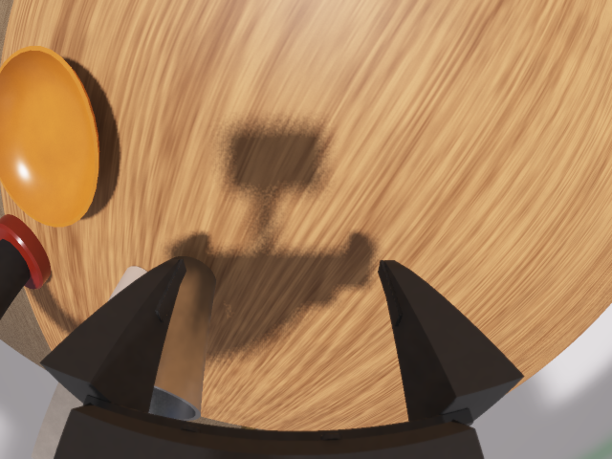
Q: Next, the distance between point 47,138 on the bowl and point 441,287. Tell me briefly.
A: About 352 millimeters, straight-line.
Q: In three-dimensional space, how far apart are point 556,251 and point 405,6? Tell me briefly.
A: Straight line: 287 millimeters.
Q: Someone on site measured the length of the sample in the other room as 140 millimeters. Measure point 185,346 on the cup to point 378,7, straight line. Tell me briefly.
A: Approximately 218 millimeters.
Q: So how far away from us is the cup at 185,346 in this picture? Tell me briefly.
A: The camera is 140 millimeters from the cup at 185,346.
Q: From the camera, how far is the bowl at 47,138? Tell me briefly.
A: The camera is 134 millimeters from the bowl at 47,138.
